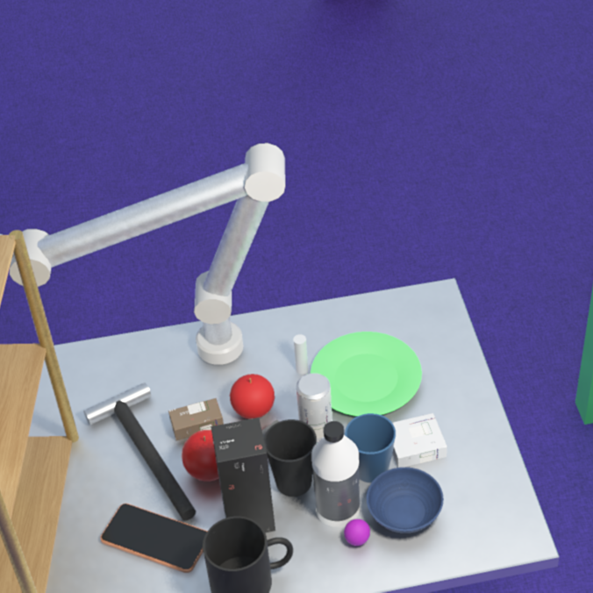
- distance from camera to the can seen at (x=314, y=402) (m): 2.03
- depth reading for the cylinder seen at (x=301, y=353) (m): 2.19
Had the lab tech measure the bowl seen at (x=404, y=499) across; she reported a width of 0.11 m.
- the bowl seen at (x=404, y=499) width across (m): 0.11
